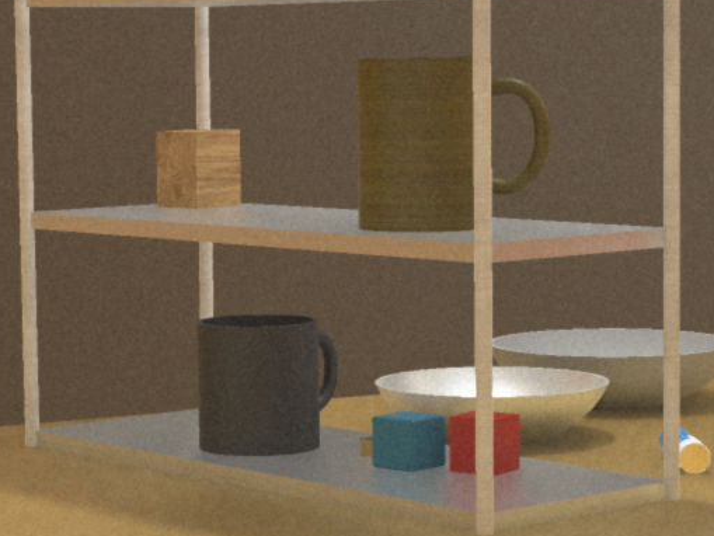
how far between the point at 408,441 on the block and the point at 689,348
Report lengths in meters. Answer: 0.5 m
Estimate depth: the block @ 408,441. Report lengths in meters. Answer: 1.59 m
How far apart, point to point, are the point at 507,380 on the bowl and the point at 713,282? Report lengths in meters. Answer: 2.99 m
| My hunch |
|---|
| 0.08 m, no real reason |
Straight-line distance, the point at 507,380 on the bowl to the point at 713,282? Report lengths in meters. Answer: 2.99 m
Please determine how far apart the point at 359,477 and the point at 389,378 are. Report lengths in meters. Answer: 0.26 m
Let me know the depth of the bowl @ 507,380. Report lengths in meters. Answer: 1.87 m
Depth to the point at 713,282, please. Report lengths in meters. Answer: 4.81 m
